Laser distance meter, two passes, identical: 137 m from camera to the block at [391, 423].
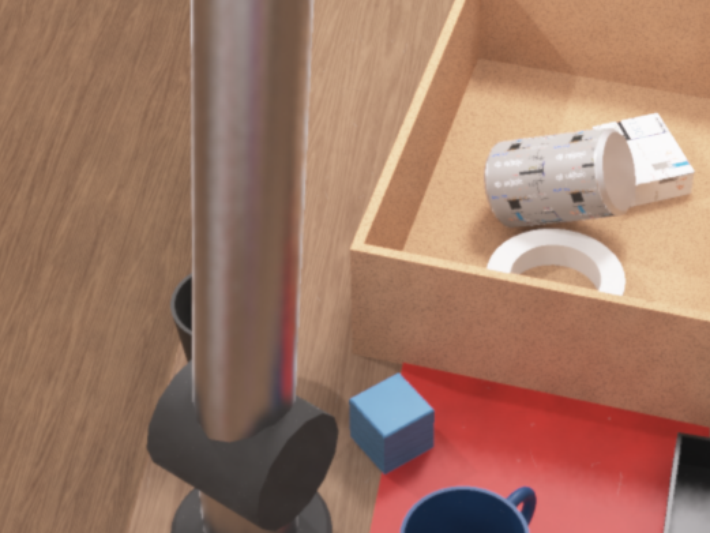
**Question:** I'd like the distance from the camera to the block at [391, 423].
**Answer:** About 137 cm, going by the photo. Is 137 m a typo?

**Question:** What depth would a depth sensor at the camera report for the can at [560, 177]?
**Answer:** Roughly 150.1 cm from the viewpoint.

